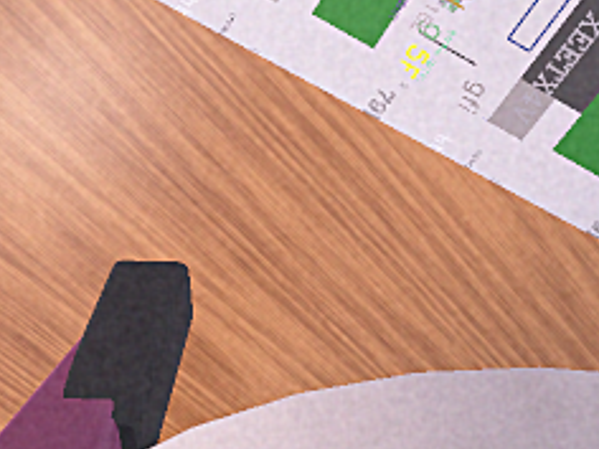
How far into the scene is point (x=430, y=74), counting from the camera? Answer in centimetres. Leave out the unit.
23.4
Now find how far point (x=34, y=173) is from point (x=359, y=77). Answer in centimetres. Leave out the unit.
10.4
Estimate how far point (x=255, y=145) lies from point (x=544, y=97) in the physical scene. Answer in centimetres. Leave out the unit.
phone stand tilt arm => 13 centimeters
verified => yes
8.6
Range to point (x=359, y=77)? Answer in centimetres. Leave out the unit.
23.6
